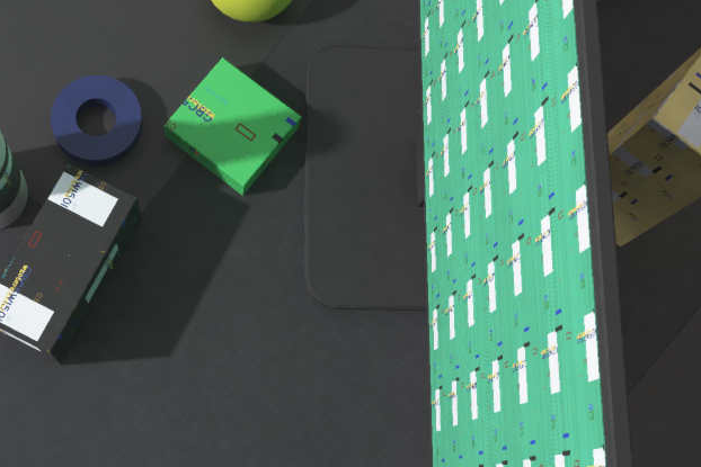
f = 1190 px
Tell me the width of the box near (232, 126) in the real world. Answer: approximately 8.2 centimeters
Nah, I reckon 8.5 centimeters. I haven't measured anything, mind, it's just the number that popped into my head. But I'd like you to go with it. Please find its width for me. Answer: approximately 8.2 centimeters
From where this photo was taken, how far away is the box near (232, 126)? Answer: approximately 93.9 centimeters
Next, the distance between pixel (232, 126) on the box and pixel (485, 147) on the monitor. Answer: approximately 29.9 centimeters
